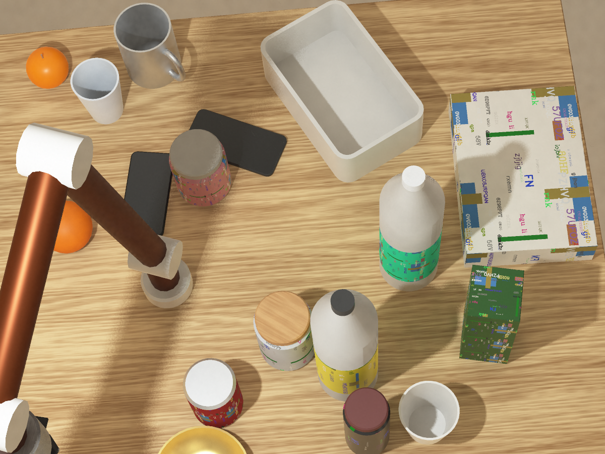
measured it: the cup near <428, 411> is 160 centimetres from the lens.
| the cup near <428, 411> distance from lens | 160 centimetres. |
